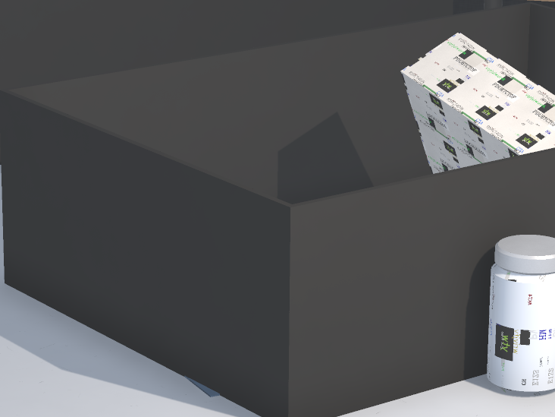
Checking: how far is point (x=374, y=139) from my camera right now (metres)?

2.24 m

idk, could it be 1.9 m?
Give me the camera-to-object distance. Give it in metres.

2.24 m

